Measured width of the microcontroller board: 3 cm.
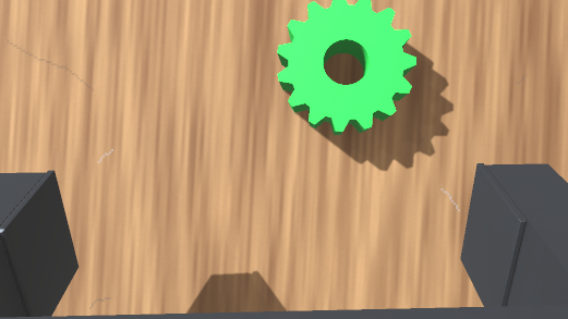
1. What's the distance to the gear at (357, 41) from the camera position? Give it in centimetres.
12.3 cm.
